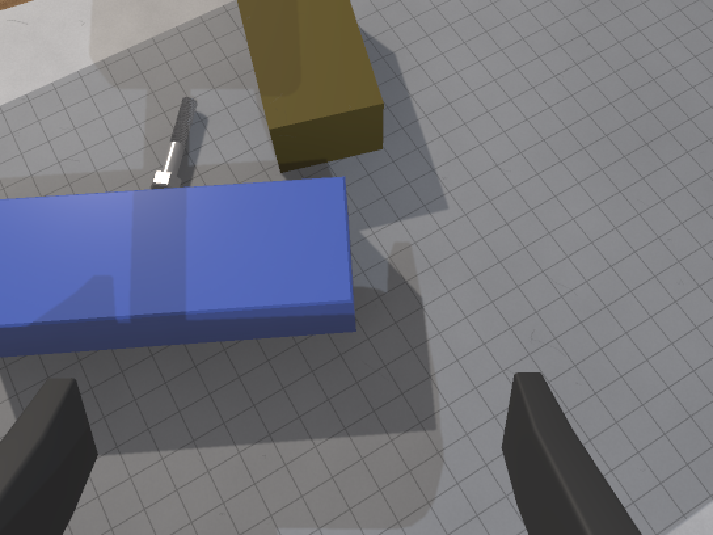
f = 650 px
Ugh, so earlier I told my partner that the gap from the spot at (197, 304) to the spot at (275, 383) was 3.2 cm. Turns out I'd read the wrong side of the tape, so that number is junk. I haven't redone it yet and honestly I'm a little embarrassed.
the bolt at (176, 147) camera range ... 24.4 cm
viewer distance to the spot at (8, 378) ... 22.1 cm
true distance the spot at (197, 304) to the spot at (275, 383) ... 4.2 cm
